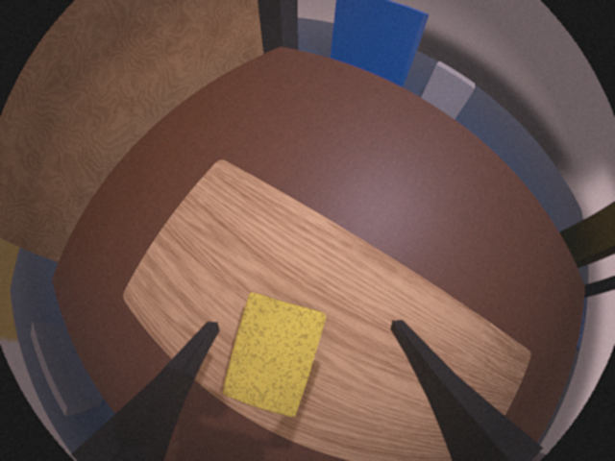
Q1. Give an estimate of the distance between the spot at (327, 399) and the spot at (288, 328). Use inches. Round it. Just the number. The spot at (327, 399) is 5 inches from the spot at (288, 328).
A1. 5

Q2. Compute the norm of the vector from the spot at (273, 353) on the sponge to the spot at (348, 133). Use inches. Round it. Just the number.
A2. 15

